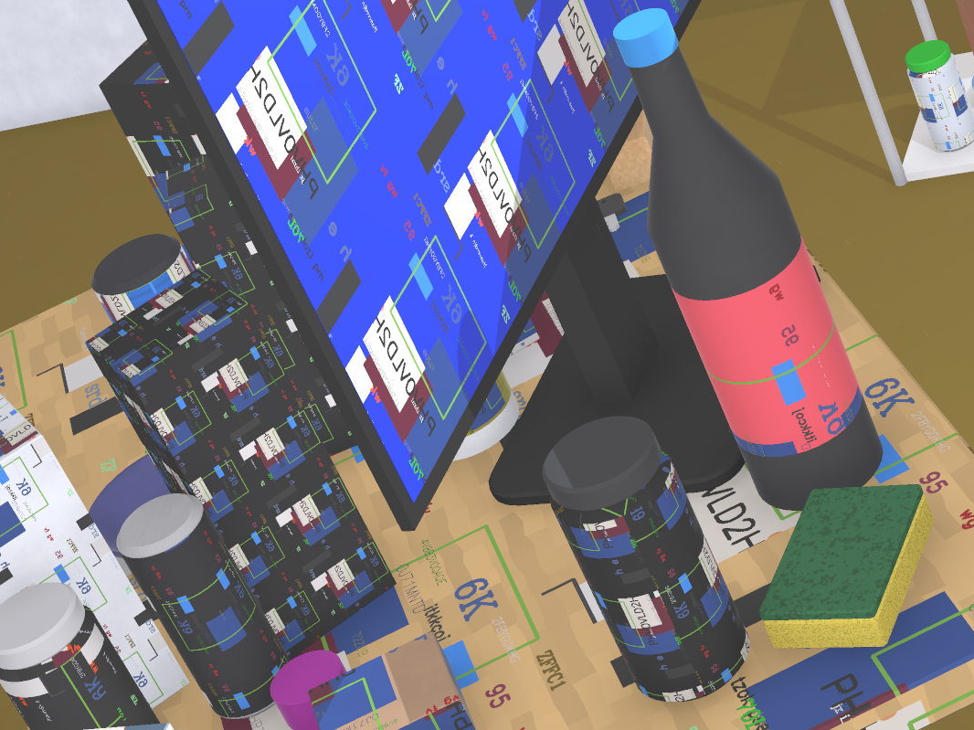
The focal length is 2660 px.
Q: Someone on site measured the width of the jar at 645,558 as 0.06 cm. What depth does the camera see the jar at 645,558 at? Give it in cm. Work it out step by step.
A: 0.06 cm can't be right, so I'll go by the picture.
Physical span ~ 6.4 cm
Edge pixels: (590, 586), (702, 532)
Apparent span = sqrt((702 - 590)**2 + (586 - 532)**2) = 124 px
Depth = focal length * physical span / apparent span = 2660 * 6.4 / 124 = 137.3 cm
